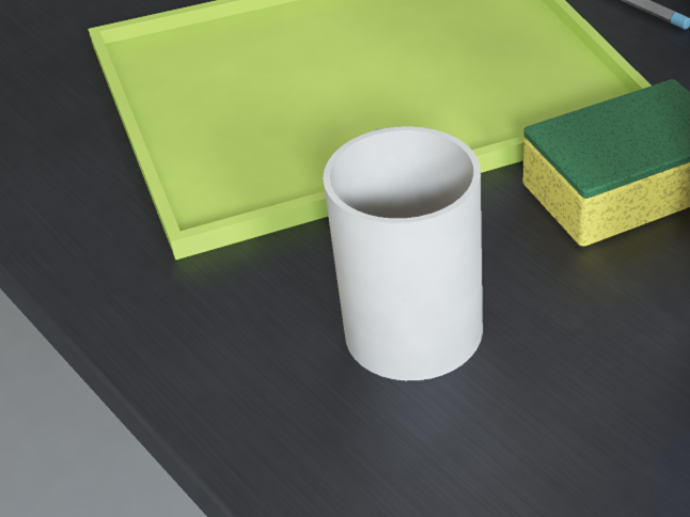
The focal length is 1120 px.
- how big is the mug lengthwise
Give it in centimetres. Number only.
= 12
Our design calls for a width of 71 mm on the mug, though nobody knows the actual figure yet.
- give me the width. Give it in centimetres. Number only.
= 6.7
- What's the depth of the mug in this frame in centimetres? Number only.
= 49.2
